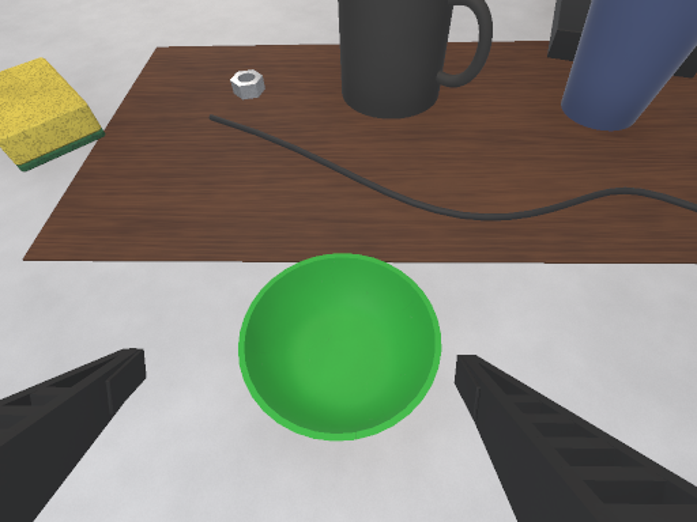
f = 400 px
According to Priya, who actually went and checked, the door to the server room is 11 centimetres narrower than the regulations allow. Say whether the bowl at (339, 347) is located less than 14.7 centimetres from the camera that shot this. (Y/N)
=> N
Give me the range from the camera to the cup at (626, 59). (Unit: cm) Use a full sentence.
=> In camera coordinates, the cup at (626, 59) has a depth of 28.1 centimetres.
